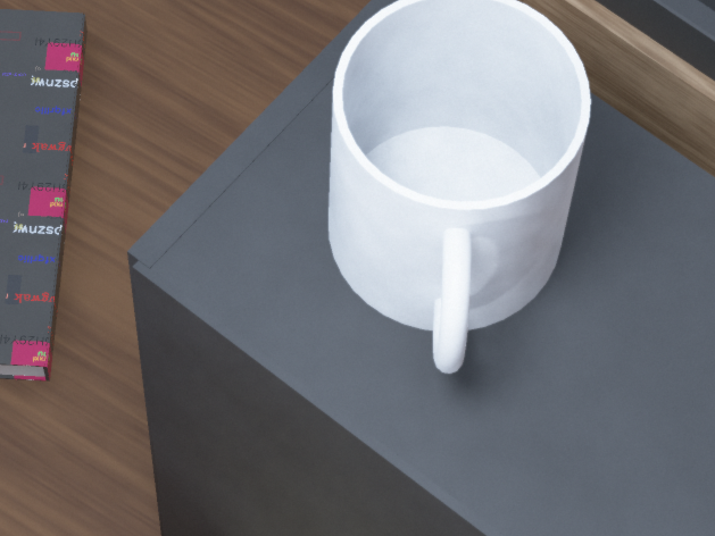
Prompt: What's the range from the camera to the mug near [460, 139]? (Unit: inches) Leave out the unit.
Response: 37.7

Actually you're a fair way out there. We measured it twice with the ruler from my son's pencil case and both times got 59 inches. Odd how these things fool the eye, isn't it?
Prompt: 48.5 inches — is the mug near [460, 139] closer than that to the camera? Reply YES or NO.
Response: NO

